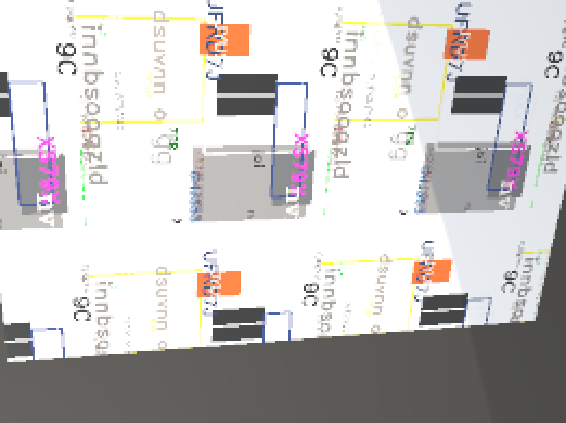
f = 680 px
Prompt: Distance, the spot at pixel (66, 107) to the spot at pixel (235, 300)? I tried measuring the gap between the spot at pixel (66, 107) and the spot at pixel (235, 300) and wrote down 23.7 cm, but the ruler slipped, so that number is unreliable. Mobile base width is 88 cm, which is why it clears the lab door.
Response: 12.7 cm

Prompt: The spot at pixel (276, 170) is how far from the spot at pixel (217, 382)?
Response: 12.1 cm

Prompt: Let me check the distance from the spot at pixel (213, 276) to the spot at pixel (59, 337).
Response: 8.3 cm

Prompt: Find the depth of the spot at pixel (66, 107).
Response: 29.5 cm

